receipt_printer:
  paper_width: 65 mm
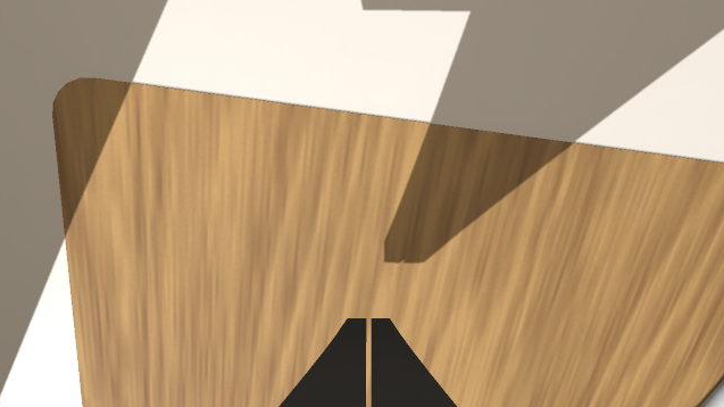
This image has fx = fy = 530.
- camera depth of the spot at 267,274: 133 mm
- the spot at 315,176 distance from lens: 122 mm
